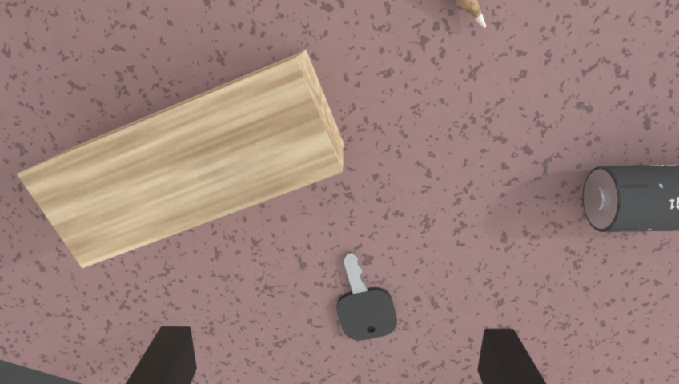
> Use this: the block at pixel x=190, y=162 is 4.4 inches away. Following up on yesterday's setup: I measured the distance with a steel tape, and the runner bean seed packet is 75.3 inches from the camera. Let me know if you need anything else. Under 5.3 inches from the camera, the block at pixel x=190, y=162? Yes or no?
yes
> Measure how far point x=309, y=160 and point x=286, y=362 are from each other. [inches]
Going straight from point x=309, y=160 to point x=286, y=362 covers 3.8 inches.
